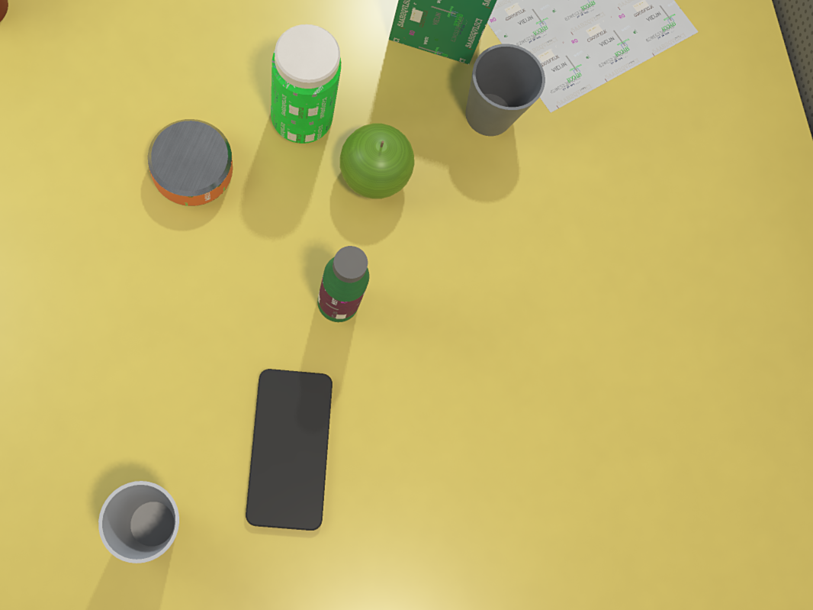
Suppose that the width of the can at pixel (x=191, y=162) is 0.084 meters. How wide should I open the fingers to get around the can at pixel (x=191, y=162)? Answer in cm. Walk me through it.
Real size ≈ 8.4 cm (your figure)
No estimate is needed, so the answer is 8.4 cm.
